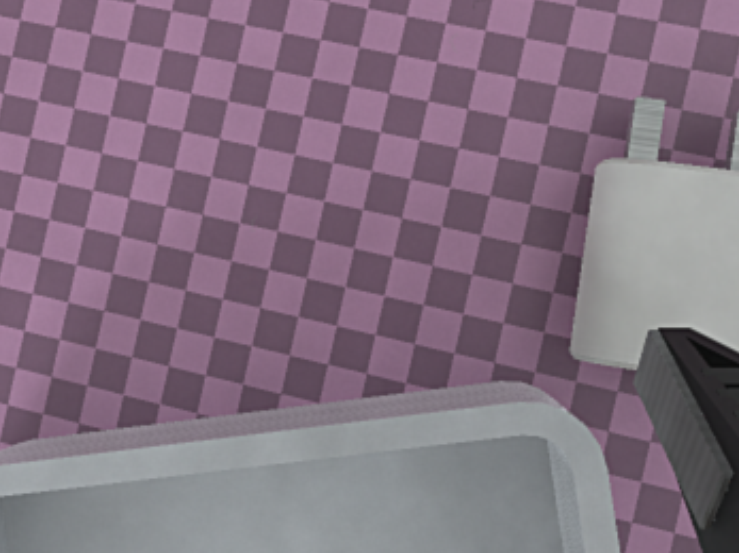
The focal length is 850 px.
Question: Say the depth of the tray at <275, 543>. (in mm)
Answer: about 205mm

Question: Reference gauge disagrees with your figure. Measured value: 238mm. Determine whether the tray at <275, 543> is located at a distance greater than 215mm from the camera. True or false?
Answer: true

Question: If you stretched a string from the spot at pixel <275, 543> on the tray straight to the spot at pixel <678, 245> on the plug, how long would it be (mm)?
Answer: about 134mm

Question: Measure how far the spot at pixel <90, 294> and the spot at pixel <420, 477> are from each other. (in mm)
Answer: about 109mm

